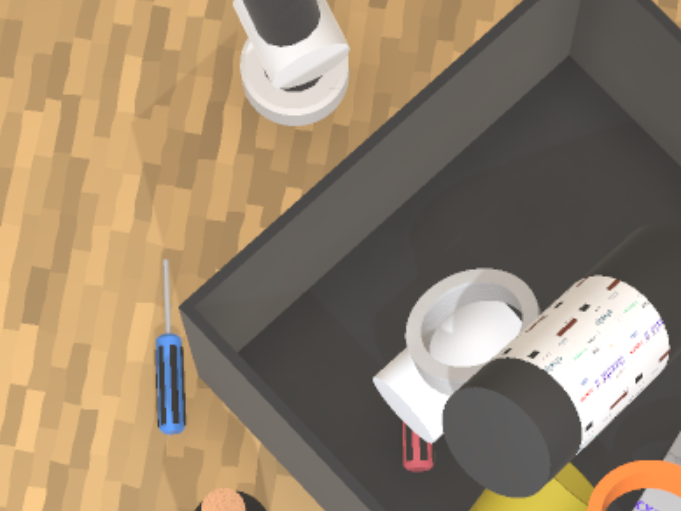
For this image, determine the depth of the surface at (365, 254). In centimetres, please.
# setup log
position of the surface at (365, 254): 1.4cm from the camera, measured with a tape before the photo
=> I think there's been a mix-up: it looks like 211cm, not 1.4cm.
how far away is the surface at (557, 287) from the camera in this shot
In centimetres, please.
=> 210cm.
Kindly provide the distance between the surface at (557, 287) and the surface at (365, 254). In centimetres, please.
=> 15cm.
